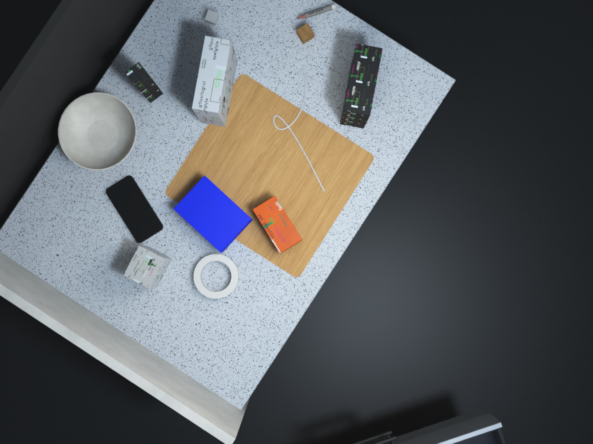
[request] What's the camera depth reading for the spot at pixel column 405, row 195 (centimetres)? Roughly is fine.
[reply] It's roughly 278 cm from the lens.
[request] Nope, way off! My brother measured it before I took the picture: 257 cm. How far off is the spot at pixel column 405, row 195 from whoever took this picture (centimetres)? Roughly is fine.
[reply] I'll go with the given 257 cm.
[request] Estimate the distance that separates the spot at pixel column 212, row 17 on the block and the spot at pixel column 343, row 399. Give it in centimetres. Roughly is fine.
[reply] Straight line: 121 cm.
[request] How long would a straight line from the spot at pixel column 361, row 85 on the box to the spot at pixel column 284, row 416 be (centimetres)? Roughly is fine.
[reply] Straight line: 116 cm.
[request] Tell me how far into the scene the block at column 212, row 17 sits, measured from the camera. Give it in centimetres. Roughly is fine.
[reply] The depth is 195 cm.
